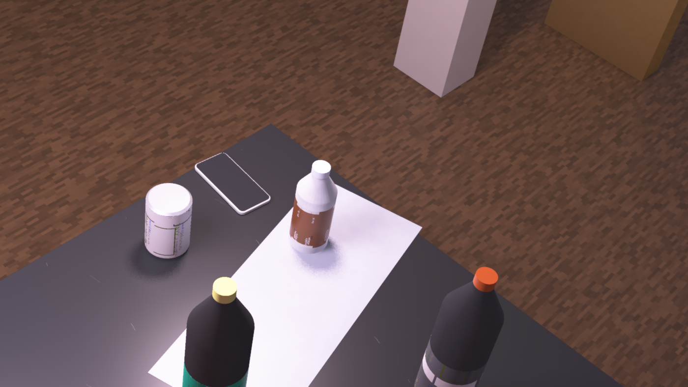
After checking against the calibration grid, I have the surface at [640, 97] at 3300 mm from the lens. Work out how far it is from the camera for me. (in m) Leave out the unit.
3.3

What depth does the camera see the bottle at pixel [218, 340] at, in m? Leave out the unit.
1.32

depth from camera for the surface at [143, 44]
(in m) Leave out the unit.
3.11

